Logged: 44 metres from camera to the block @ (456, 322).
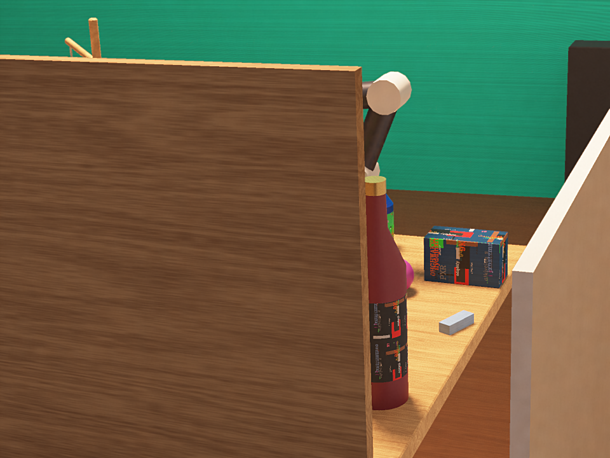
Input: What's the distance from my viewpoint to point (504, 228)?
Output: 4.4 metres.
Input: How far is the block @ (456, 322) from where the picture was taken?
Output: About 1.72 metres, going by the photo. Is 44 metres a typo?
